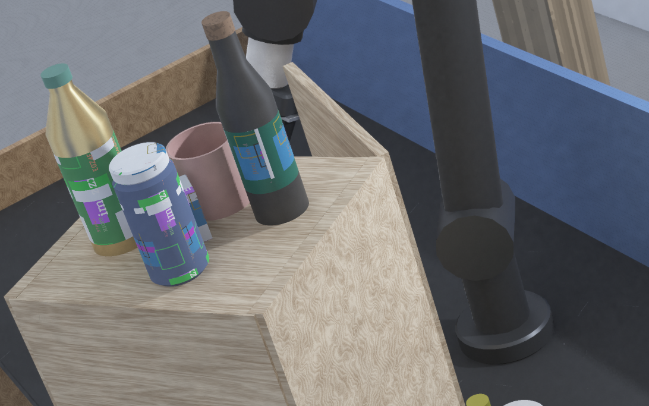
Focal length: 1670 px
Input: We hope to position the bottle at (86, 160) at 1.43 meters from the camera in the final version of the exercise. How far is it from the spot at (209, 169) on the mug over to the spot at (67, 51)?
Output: 4.01 meters
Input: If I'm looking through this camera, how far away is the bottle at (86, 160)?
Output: 1.74 meters
